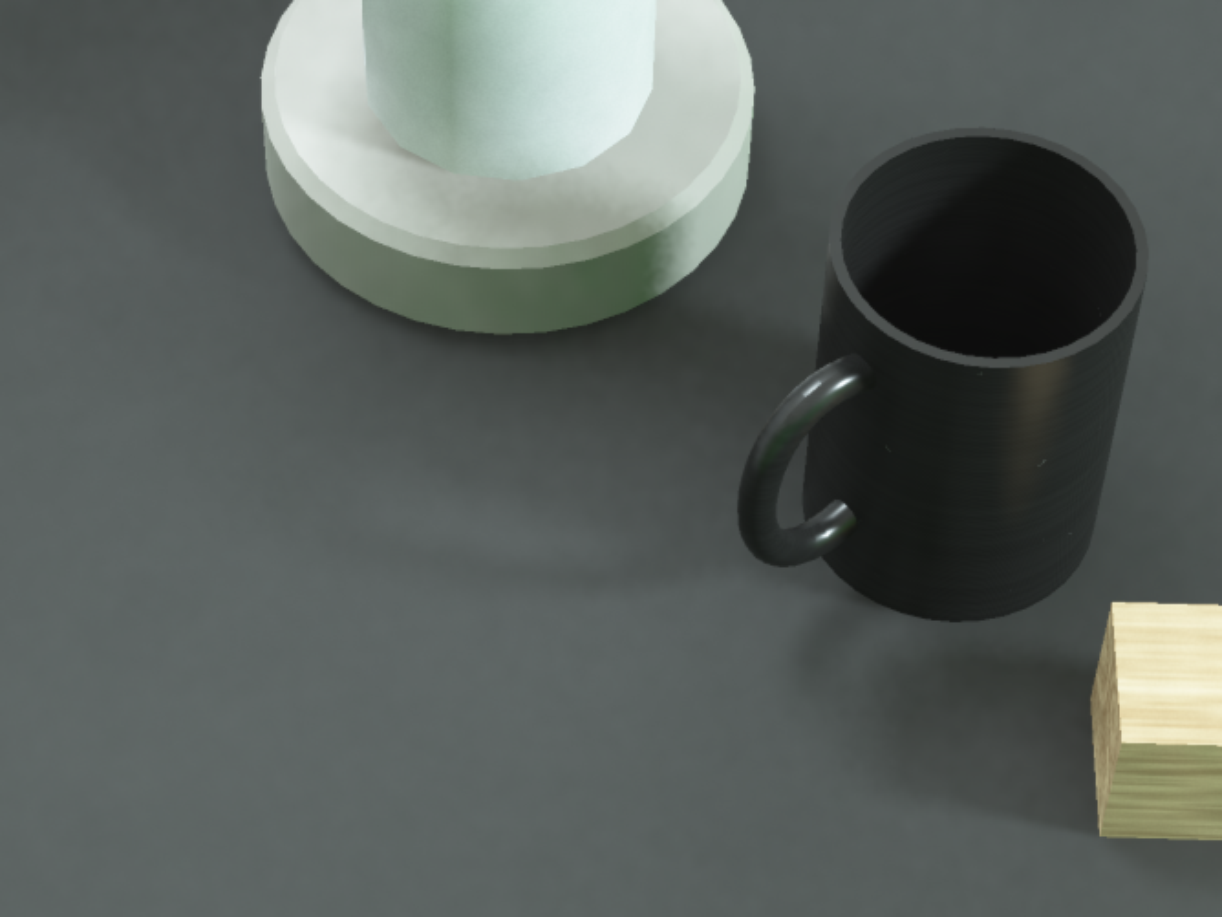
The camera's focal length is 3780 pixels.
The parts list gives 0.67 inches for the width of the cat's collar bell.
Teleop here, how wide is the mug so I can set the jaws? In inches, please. 3.1
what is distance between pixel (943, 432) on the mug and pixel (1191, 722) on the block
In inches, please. 3.7
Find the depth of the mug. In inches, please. 36.8
